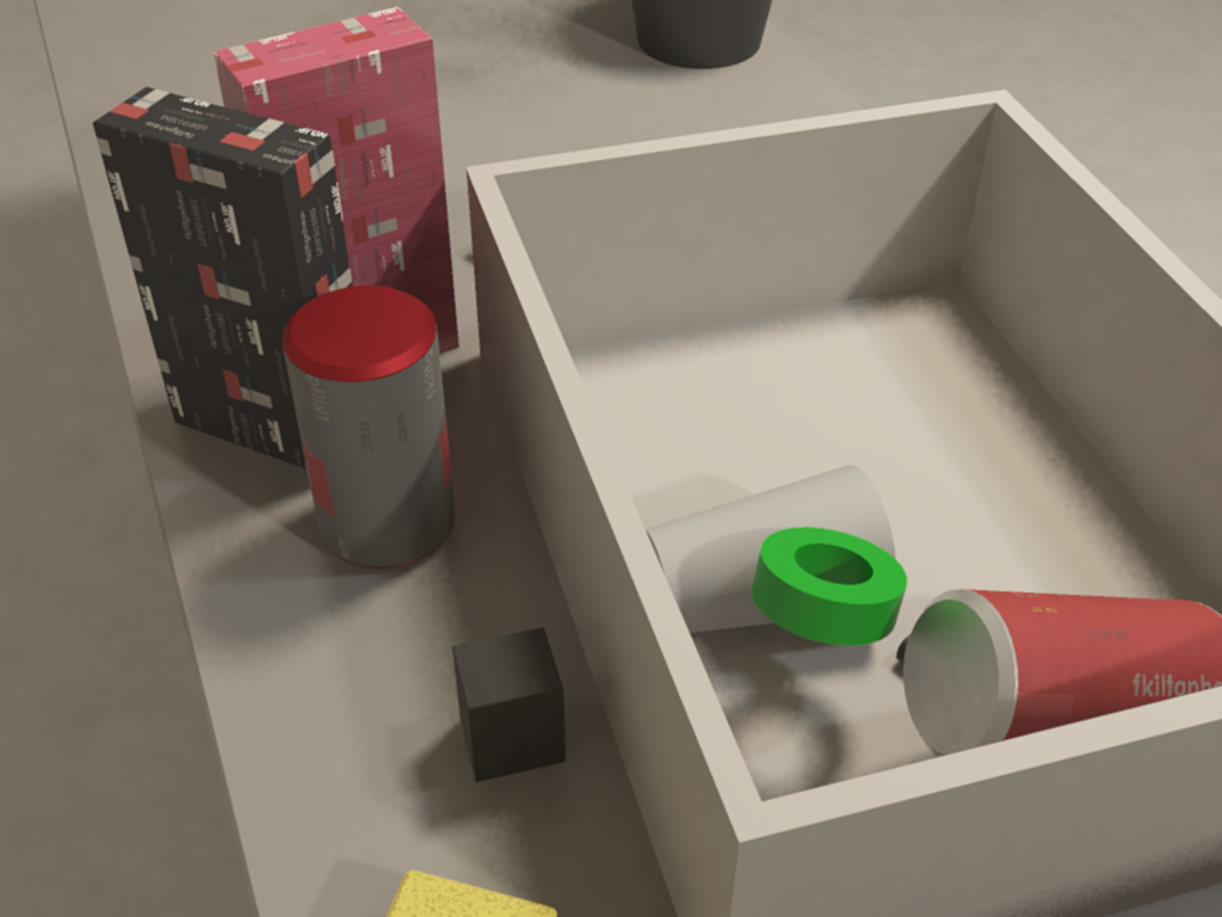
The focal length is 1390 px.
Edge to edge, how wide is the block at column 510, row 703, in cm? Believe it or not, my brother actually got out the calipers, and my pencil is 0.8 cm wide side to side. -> 4.1 cm
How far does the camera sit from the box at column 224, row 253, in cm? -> 63.1 cm
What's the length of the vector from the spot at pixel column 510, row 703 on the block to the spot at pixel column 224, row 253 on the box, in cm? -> 24.9 cm
